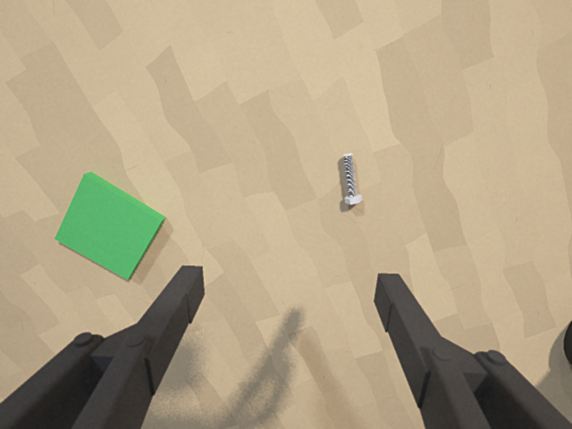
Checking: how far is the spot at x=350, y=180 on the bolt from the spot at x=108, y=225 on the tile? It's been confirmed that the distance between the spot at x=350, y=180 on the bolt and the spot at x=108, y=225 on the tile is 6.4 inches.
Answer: 6.4 inches, going by the figure you gave.
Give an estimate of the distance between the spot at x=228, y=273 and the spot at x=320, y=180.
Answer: Straight line: 3.7 inches.
